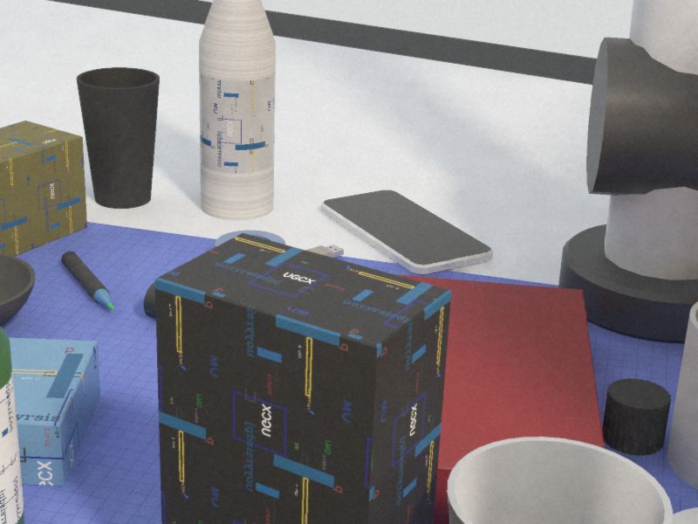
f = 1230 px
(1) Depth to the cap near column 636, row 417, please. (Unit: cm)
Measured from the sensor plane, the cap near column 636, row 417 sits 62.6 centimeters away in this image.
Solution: 62.6
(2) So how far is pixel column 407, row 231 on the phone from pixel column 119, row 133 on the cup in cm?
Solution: 22.2
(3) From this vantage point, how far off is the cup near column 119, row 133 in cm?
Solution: 89.8
